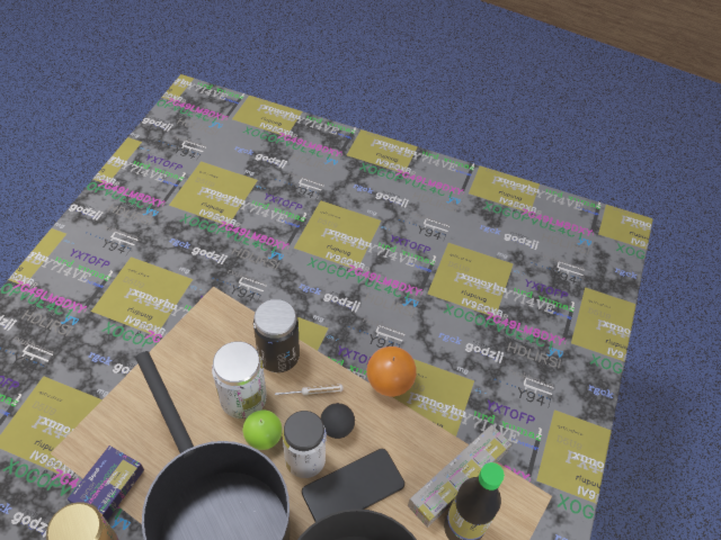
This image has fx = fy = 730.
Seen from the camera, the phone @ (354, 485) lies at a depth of 114 centimeters.
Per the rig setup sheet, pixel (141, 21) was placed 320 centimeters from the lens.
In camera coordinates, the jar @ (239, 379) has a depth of 118 centimeters.
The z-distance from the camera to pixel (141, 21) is 320 centimeters.
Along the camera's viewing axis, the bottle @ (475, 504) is 104 centimeters out.
